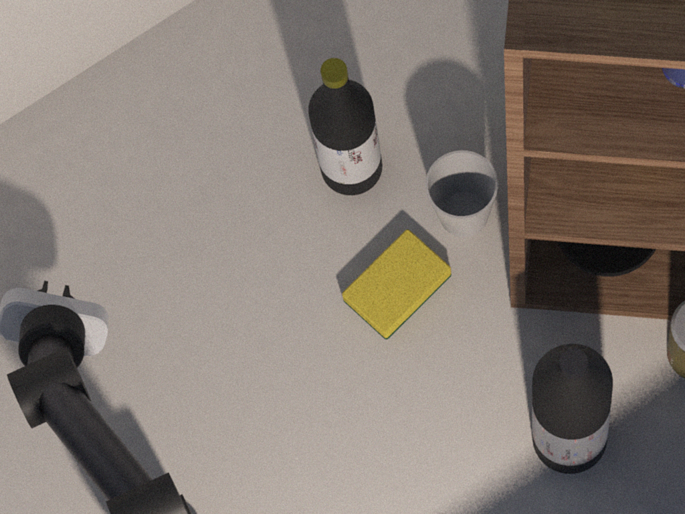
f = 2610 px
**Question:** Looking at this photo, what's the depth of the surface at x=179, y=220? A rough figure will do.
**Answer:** 3.2 m

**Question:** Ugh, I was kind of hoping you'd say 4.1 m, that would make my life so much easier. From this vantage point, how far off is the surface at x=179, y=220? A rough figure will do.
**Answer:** 3.2 m

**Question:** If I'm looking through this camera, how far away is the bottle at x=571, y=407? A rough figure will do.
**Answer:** 2.8 m

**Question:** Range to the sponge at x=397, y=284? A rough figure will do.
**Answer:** 3.1 m

